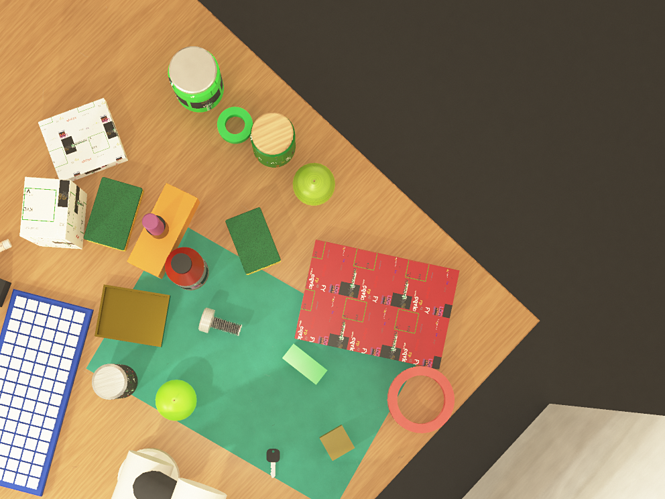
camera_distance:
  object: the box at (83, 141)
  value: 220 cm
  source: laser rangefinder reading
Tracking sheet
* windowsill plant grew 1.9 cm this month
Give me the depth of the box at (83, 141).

Seen from the camera, the box at (83, 141) lies at a depth of 220 cm.

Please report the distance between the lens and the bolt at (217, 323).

The bolt at (217, 323) has a depth from the camera of 218 cm.

